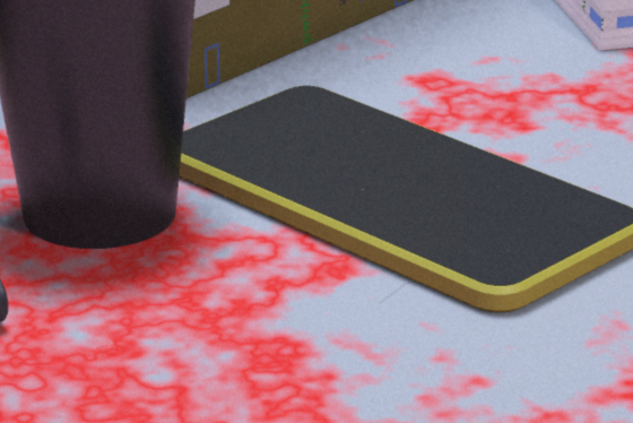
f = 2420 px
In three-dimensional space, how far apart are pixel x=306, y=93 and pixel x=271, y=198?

About 3 inches.

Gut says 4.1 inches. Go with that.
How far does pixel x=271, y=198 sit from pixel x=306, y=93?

About 3 inches.

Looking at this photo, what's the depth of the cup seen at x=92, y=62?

About 26.5 inches.

